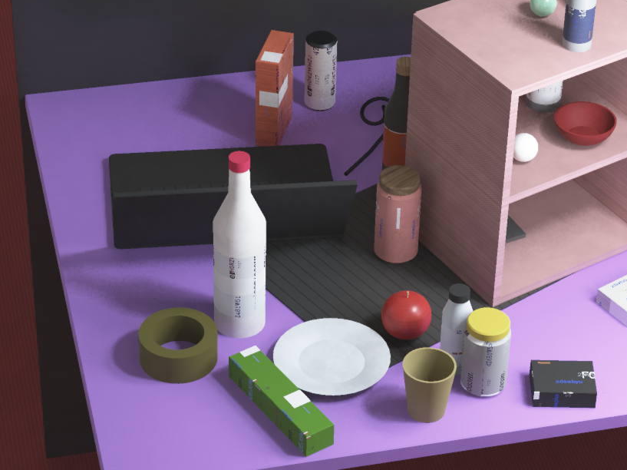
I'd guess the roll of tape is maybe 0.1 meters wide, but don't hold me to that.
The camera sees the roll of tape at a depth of 2.97 meters.
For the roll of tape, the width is 0.11 meters.
